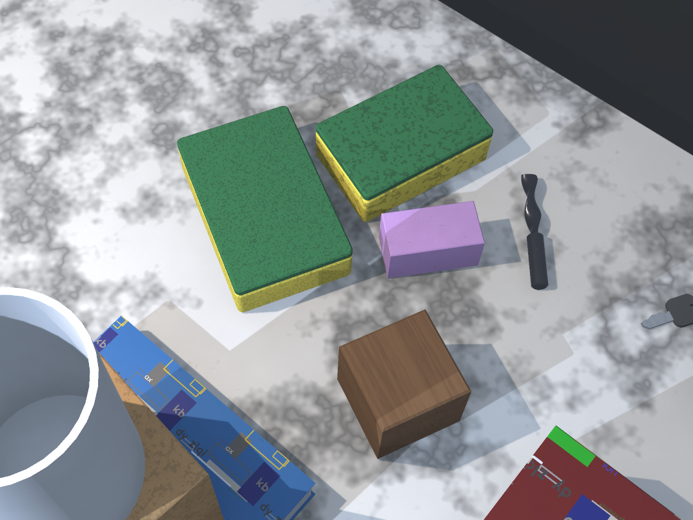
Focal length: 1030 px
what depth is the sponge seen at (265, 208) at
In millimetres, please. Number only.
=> 613
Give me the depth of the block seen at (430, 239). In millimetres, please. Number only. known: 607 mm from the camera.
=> 607
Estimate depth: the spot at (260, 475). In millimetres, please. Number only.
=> 547
